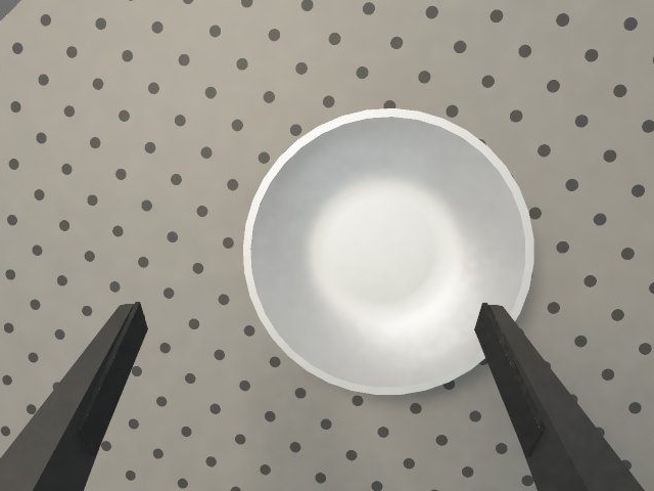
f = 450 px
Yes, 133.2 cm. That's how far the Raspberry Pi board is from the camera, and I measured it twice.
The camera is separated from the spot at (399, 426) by 20.1 cm.
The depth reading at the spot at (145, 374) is 20.7 cm.
